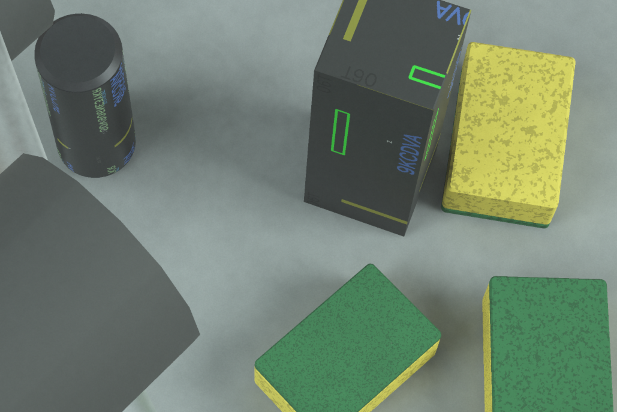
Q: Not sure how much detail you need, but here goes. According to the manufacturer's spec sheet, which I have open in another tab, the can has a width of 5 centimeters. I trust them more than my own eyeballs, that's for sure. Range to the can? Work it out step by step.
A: Actual span ≈ 5.0 cm (your figure)
Edge pixels: (46, 104), (127, 86)
Span in pixels = √((127 − 46)² + (104 − 86)²) = 83 px
Focal length ≈ 1650 px
Distance = focal length × actual span ÷ span in pixels = 1650 × 5.0 ÷ 83 = 99.4 cm
